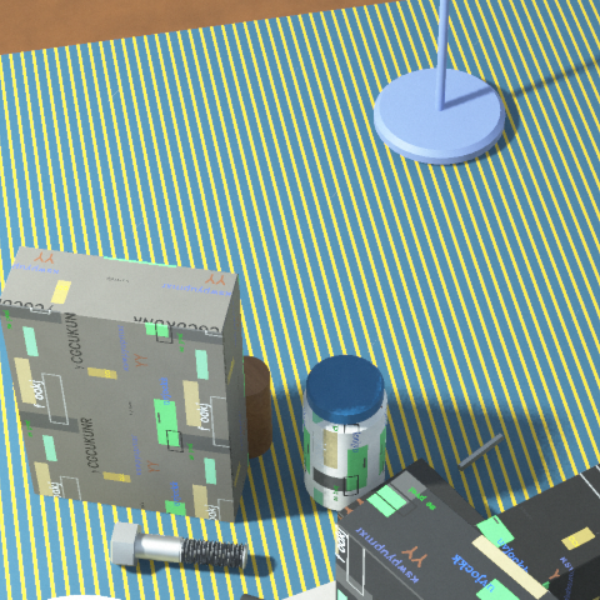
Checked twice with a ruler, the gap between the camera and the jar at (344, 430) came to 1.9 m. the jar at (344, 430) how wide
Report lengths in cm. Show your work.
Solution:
Depth = 190.0 cm, as given
Endpoints: (304, 433), (385, 433)
Apparent size = 385 − 304 = 81 px
Focal length ≈ 1920 px
True size = depth × apparent size ÷ focal length = 190.0 × 81 ÷ 1920 = 8.0 cm
